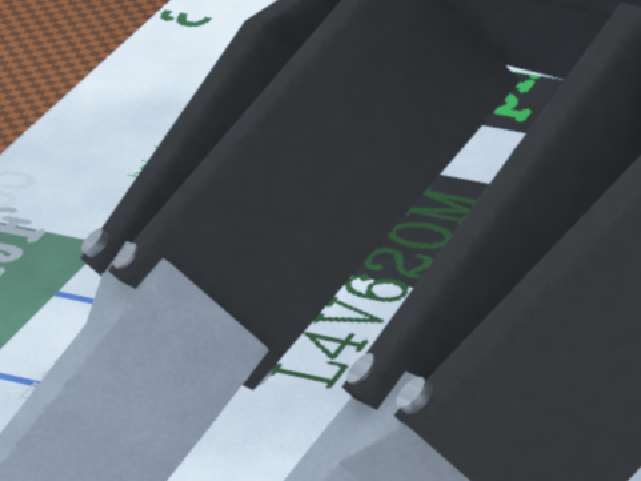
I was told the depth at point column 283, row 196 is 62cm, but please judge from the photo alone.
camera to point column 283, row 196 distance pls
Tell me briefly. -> Maybe 48.1cm.
